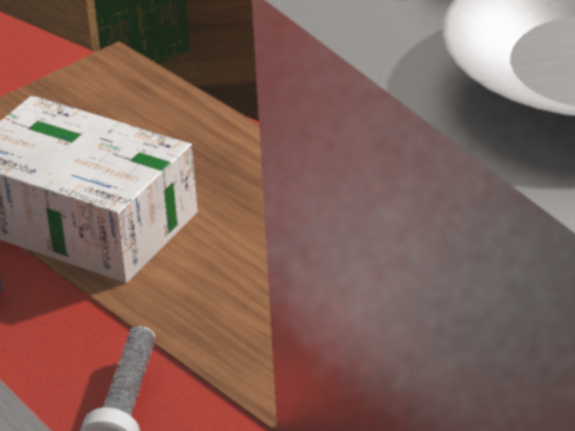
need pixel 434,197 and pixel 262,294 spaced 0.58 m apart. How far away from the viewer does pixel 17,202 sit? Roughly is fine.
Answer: 1.37 m
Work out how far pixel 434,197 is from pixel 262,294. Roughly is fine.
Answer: 0.43 m
